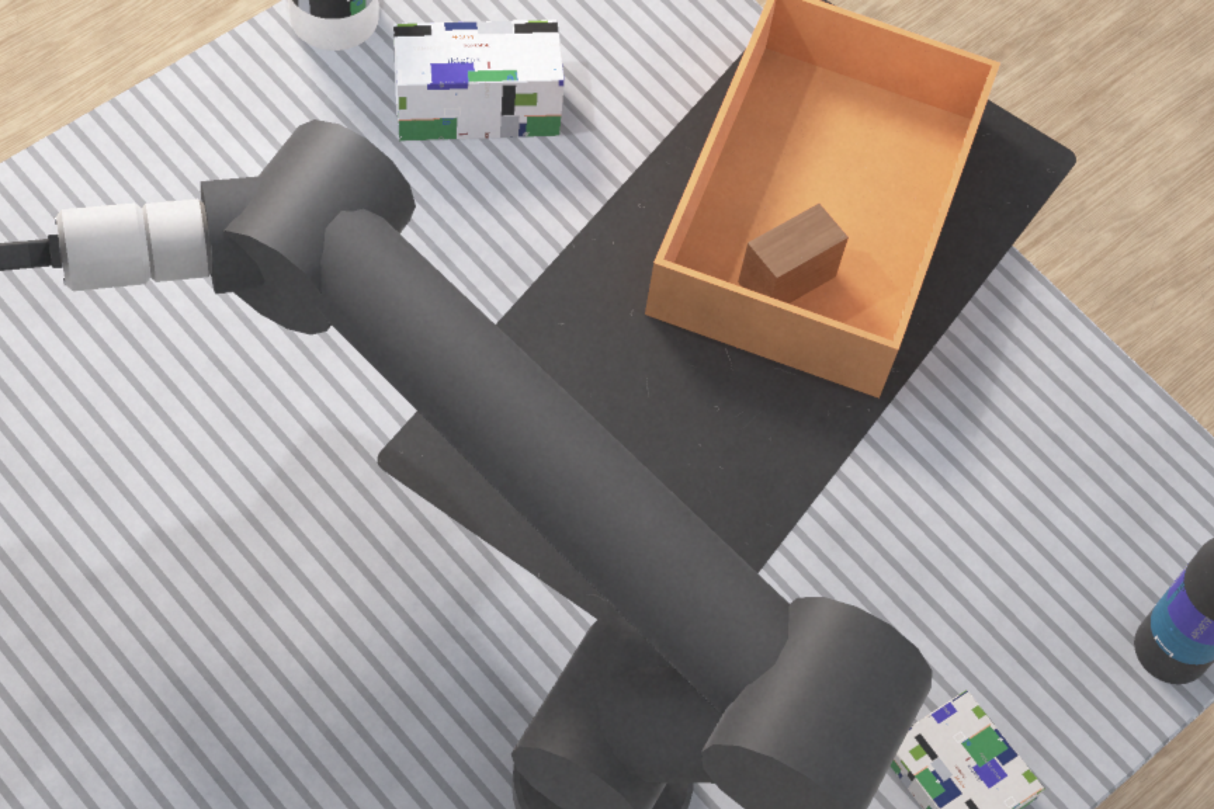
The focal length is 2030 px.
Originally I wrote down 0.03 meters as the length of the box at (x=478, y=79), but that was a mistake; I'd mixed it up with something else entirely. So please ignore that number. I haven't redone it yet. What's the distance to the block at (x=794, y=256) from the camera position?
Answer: 1.6 meters.
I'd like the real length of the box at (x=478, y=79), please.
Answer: 0.13 meters.
